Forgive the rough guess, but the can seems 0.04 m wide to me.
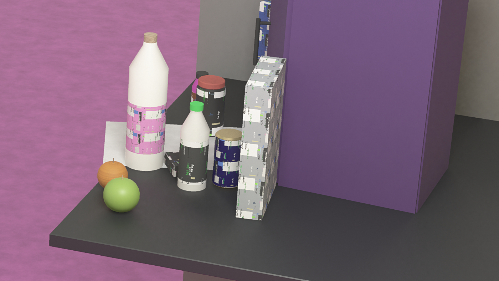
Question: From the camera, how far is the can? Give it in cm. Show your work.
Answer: Real size ≈ 5.8 cm
Edges: (213, 157), (239, 159)
Size in pixels = √((239 − 213)² + (159 − 157)²) = 26 px
Focal length ≈ 1700 px
Distance = focal length × real size ÷ size in pixels = 1700 × 5.8 ÷ 26 = 379.2 cm
